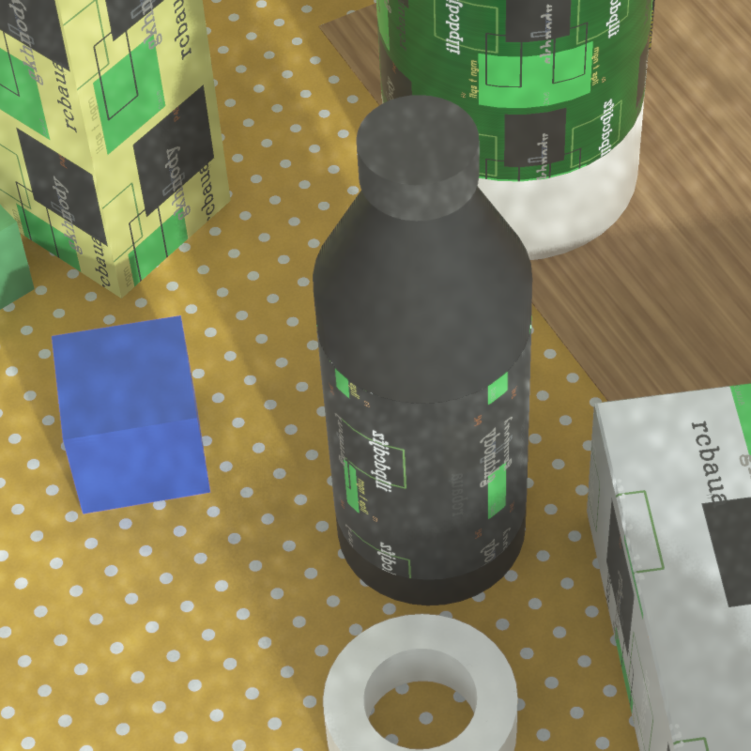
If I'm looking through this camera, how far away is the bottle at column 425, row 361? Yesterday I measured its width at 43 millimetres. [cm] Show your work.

Actual span ≈ 4.3 cm (from the question)
Opposite edges: (318, 350), (530, 350)
Span in the image = 530 − 318 = 212 px
Focal length ≈ 2160 px
Distance from the camera = focal length × actual span / span in the image = 2160 × 4.3 / 212 = 43.8 cm
